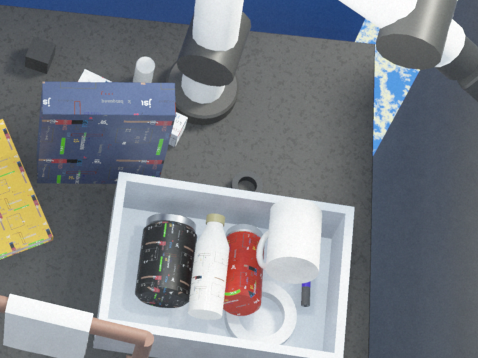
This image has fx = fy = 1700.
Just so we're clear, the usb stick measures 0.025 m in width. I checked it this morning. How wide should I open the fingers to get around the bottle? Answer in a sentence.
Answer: In reality, the bottle is 0.05 m wide.
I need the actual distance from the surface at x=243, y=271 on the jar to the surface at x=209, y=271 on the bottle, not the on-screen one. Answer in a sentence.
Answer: A straight line from the surface at x=243, y=271 on the jar to the surface at x=209, y=271 on the bottle would be 0.07 m long.
